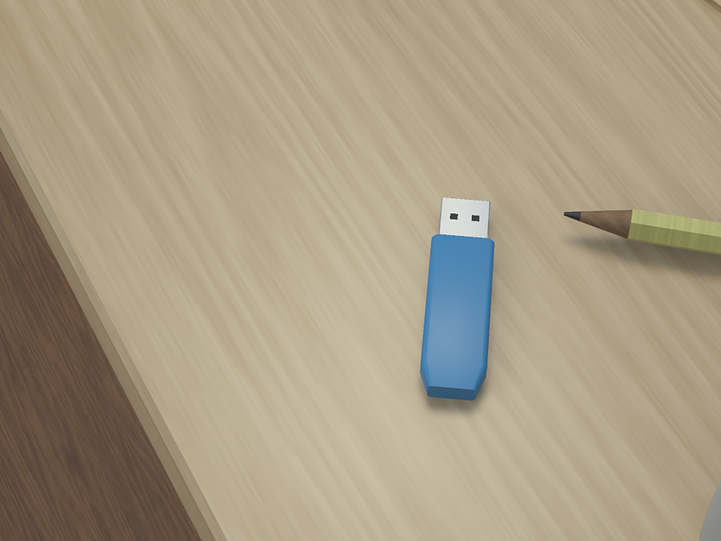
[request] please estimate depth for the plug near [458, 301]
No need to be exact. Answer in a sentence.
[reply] The depth is 0.36 metres.
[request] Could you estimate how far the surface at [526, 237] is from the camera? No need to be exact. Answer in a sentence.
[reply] I'd estimate 0.38 metres.
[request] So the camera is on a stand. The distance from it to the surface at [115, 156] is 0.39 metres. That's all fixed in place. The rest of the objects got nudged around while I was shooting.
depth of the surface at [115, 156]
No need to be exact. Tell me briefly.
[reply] 0.39 metres, as you mentioned.
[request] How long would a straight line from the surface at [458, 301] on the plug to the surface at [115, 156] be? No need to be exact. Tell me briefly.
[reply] 0.1 metres
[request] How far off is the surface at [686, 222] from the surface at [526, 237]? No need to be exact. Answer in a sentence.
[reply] I get 0.04 metres.
